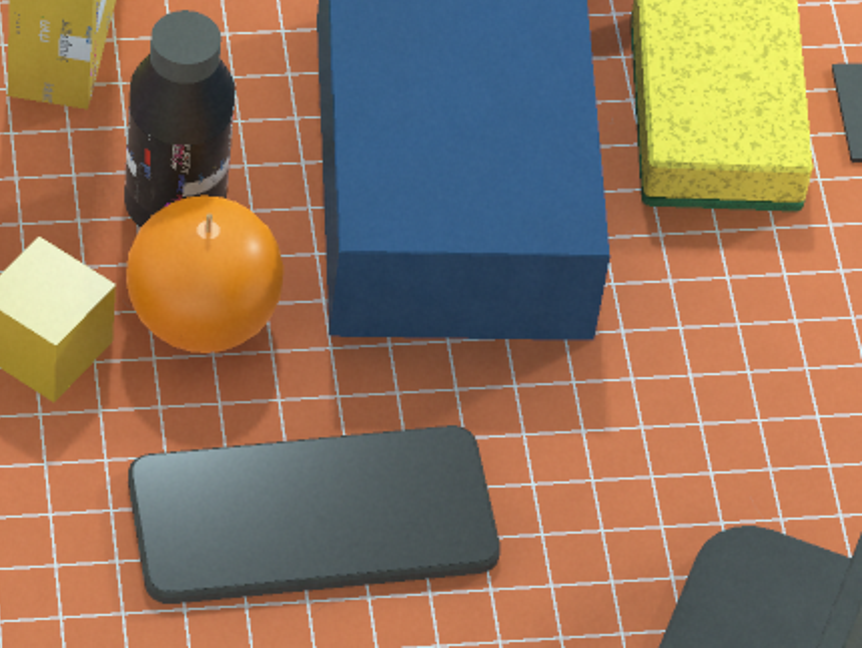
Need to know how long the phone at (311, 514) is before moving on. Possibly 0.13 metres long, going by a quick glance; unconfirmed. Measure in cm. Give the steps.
Depth ≈ 189.4 cm
Opposite edges: (137, 531), (488, 496)
Span in pixels = √((488 − 137)² + (531 − 496)²) = 353 px
Focal length ≈ 4490 px
True span = depth × span in pixels / focal length = 189.4 × 353 / 4490 = 14.9 cm
